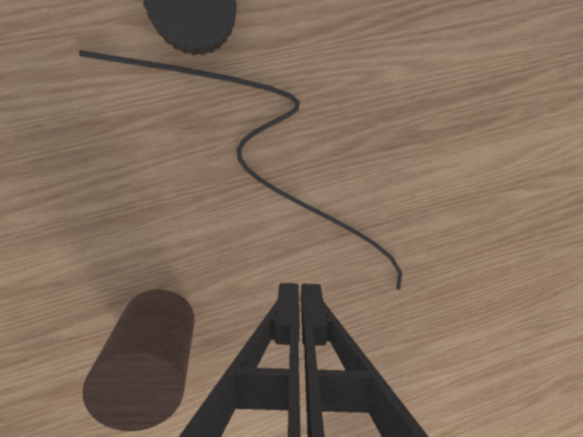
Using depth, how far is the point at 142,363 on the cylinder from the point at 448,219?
About 245 mm.
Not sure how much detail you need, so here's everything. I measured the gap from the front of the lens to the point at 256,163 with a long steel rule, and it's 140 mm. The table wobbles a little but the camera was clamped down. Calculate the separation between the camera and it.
140 mm.
